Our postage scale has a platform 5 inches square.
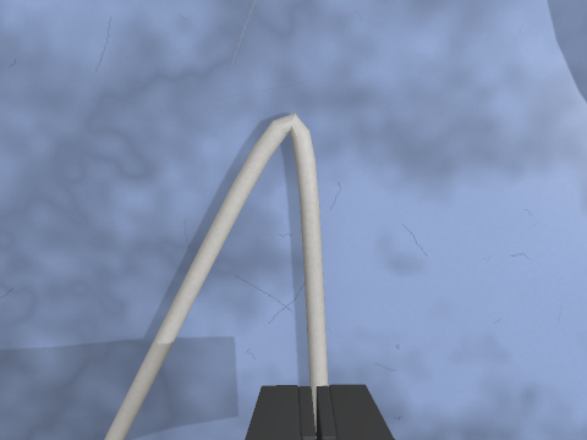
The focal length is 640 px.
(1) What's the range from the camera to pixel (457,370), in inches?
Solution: around 6 inches
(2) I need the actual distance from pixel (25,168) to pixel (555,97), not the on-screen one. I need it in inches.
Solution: around 4 inches
